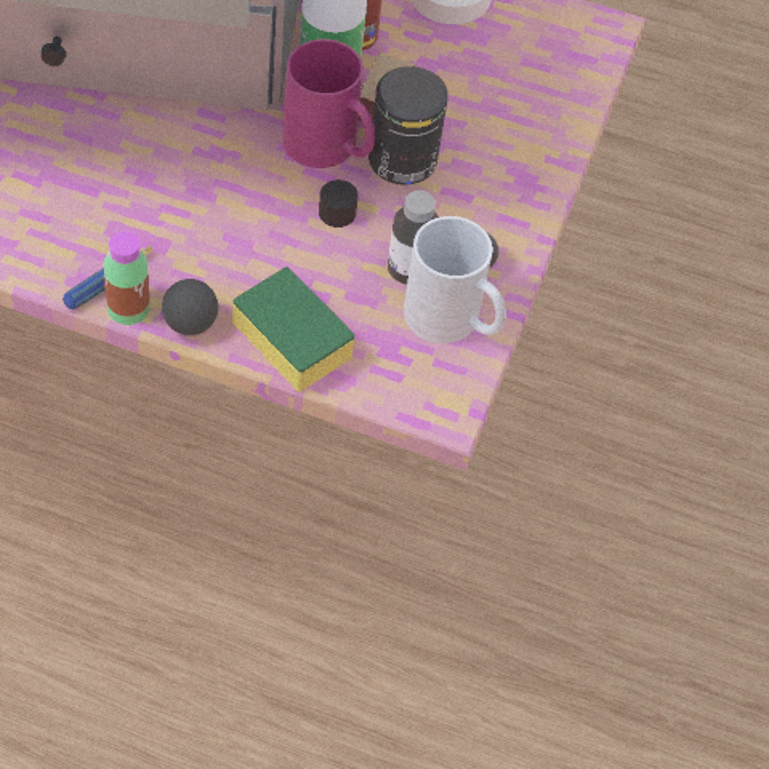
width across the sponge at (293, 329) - 0.08 m
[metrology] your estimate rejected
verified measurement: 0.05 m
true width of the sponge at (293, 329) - 0.05 m
